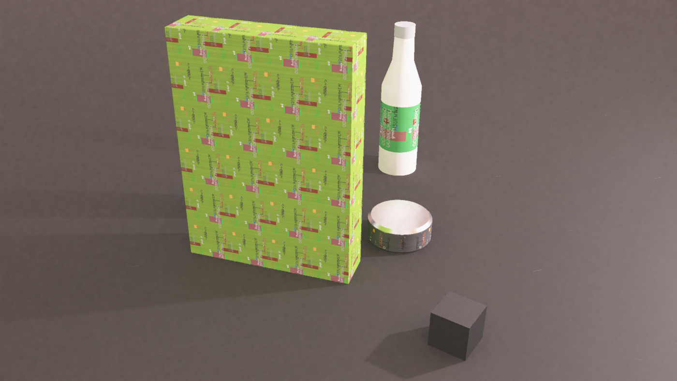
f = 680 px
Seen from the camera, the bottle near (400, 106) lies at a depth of 101 centimetres.
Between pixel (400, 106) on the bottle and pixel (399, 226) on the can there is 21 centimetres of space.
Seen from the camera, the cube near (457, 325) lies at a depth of 66 centimetres.
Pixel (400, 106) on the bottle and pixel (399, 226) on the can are 21 centimetres apart.
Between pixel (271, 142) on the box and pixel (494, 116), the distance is 61 centimetres.
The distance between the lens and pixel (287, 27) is 70 centimetres.
